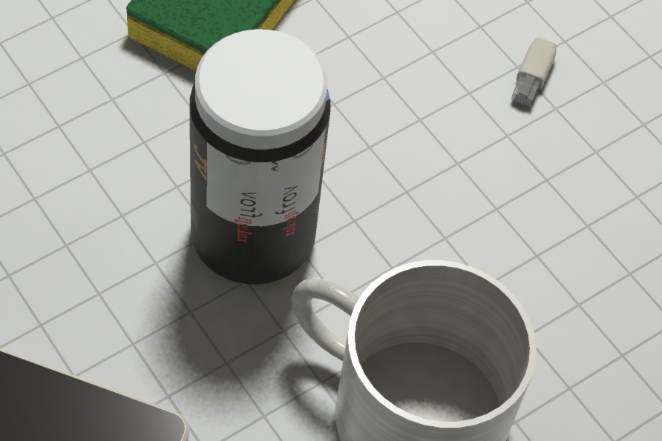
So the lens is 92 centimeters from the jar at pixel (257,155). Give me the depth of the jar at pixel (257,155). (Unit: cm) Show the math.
Distance ≈ 92.0 cm (your figure)
Answer: 92.0 cm
